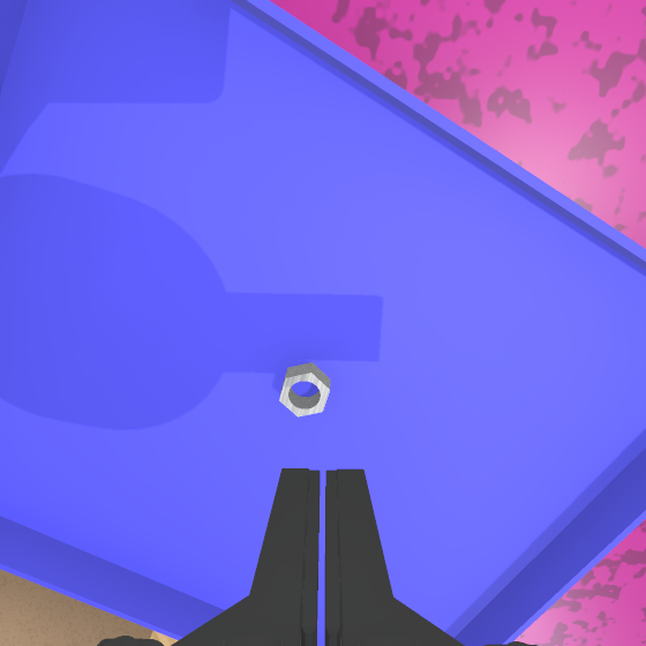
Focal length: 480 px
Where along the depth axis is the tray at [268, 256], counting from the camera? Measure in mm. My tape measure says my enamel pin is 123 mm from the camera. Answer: ~126 mm
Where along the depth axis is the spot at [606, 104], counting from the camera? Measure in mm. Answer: ~115 mm
